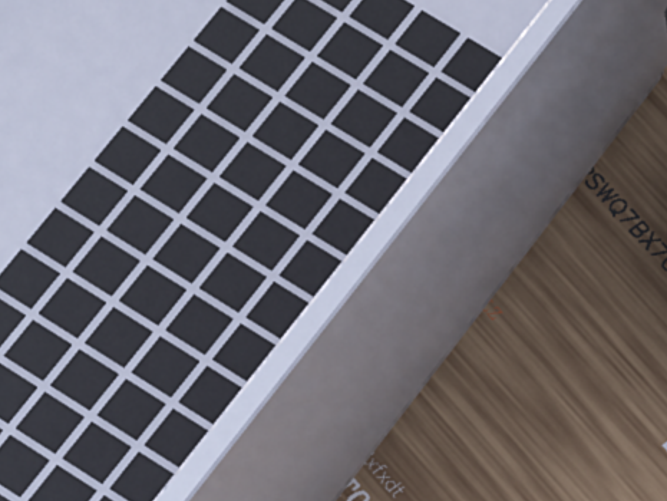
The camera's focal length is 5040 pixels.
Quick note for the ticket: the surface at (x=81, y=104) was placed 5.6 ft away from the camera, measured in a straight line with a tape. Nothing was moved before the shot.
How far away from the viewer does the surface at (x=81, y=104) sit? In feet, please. 5.6 ft
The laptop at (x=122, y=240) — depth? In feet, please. About 5.5 ft
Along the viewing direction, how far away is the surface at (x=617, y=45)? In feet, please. About 5.2 ft
